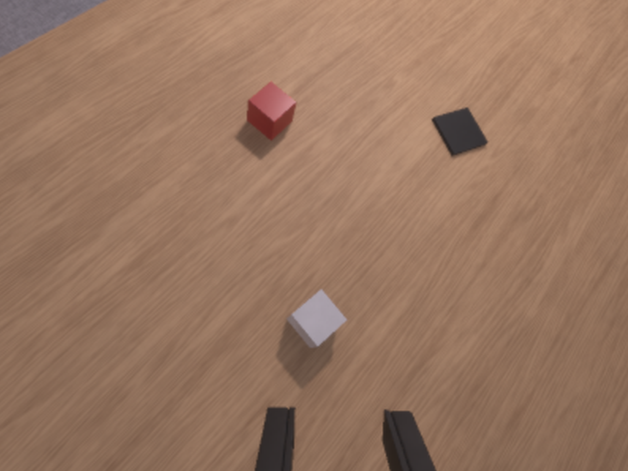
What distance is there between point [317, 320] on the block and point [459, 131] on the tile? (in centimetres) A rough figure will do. 31 centimetres
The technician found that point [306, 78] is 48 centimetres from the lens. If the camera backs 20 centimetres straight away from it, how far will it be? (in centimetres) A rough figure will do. That would be 68 centimetres.
